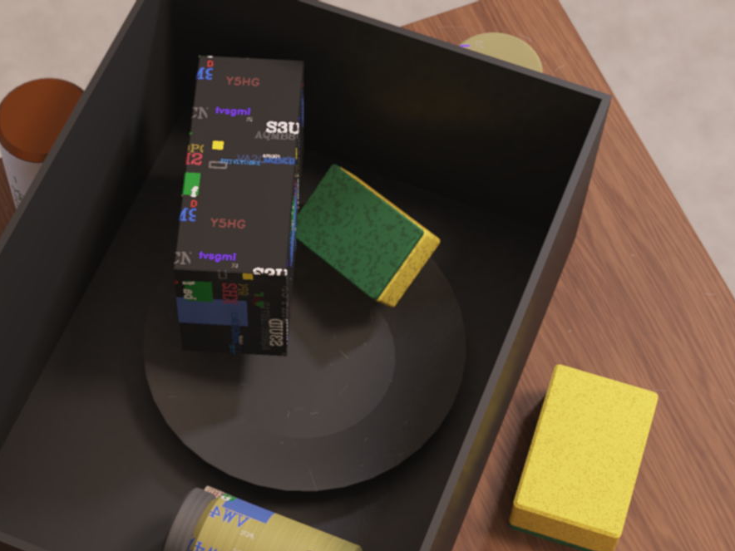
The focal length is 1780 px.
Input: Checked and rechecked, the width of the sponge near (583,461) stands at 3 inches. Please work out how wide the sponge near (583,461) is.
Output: 3 inches
